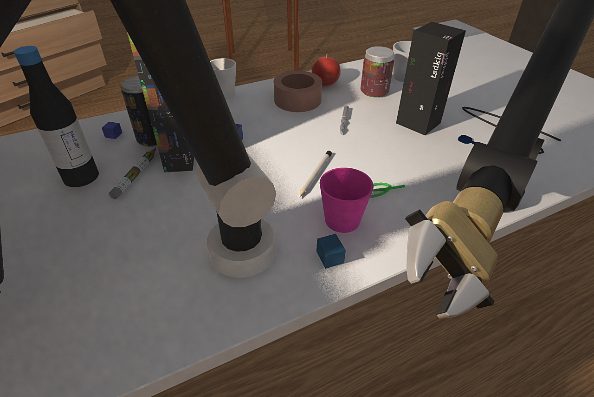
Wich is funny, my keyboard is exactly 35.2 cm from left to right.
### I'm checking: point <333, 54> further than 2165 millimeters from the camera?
Yes.

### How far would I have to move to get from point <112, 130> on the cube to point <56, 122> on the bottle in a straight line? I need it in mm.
About 181 millimeters.

